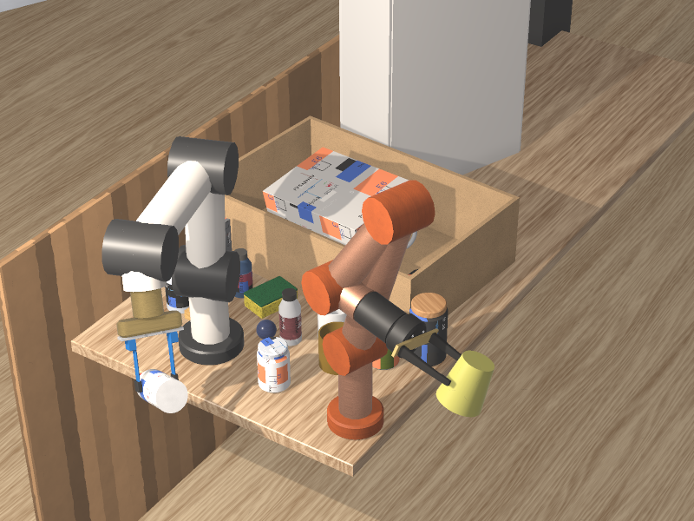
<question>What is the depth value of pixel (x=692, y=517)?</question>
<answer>3.9 m</answer>
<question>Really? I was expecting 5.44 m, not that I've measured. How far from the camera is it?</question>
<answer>3.9 m</answer>
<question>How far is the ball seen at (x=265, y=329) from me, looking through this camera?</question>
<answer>3.09 m</answer>
